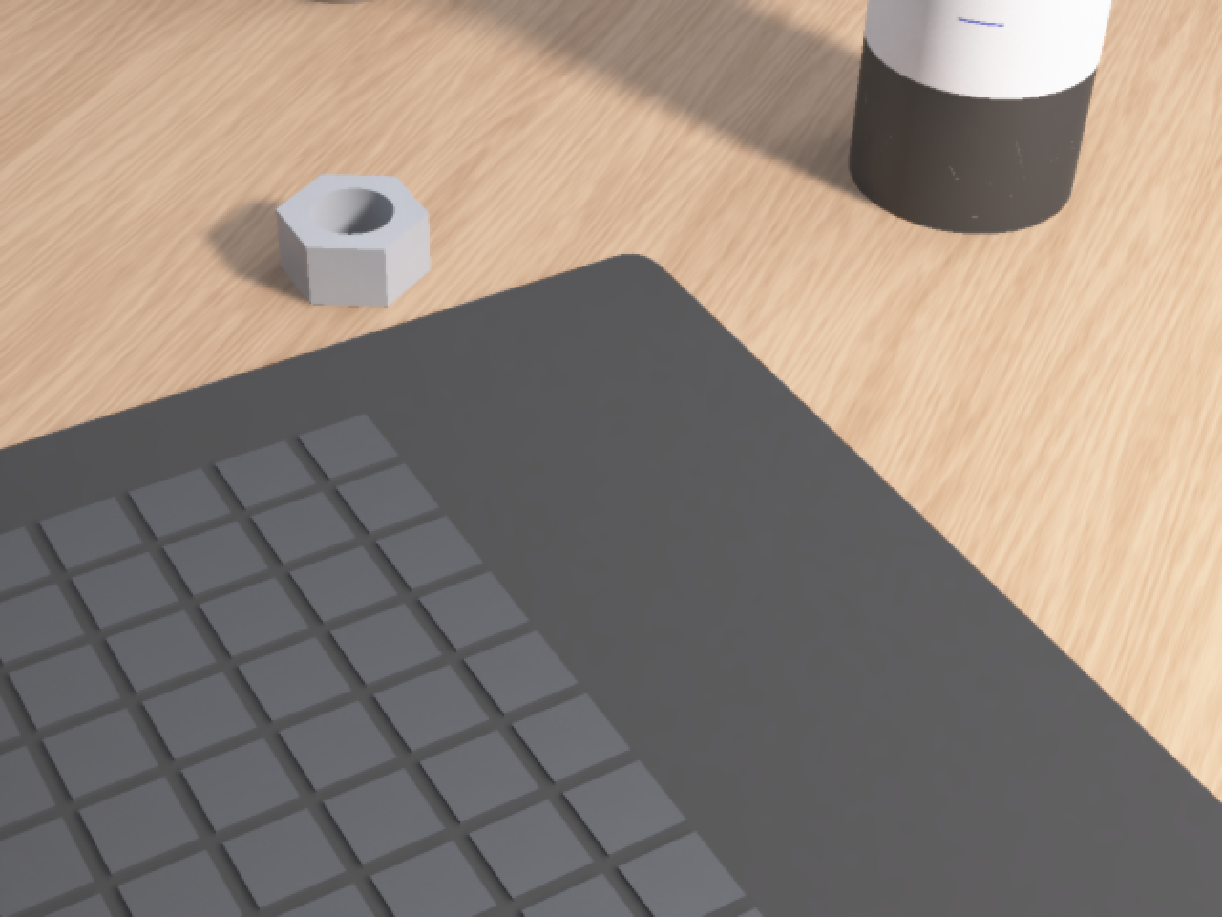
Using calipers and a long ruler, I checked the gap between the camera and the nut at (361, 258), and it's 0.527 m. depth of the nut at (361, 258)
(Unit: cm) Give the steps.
Distance from the camera = 52.7 cm, as given
No estimate is needed, so the answer is 52.7 cm.
